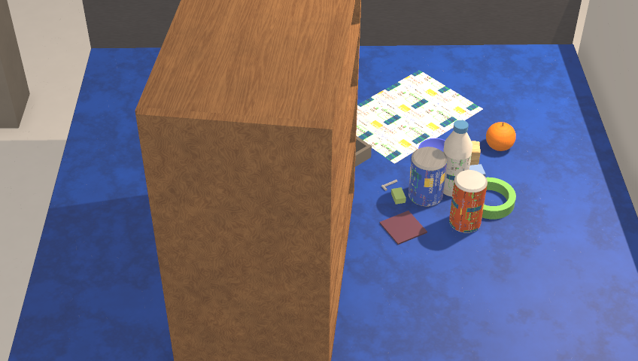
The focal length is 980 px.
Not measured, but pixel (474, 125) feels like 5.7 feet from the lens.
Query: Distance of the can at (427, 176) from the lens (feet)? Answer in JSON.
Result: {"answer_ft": 6.6}
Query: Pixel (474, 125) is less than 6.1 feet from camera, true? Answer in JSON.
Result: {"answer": false}
